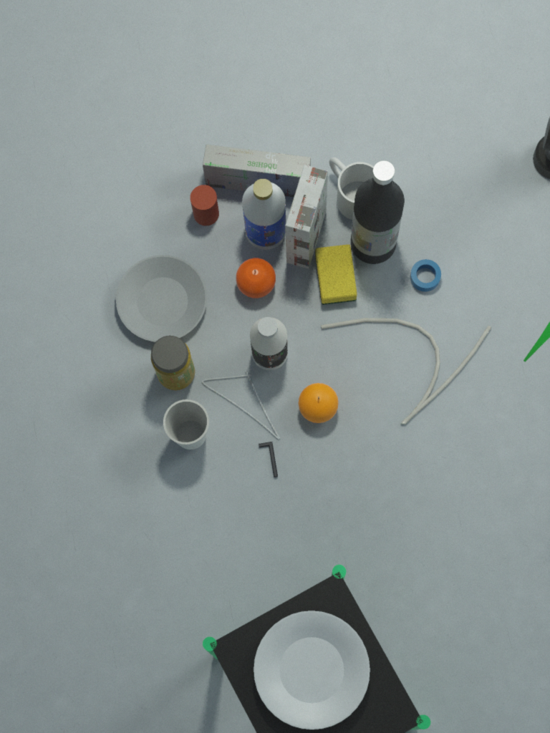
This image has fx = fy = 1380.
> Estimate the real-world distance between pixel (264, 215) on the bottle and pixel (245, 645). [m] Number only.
0.67
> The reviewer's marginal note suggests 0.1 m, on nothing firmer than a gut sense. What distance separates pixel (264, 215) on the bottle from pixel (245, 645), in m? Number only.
0.67
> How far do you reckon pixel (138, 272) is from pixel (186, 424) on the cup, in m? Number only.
0.27
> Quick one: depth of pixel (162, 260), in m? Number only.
2.26
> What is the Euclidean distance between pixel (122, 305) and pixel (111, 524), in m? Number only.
0.36
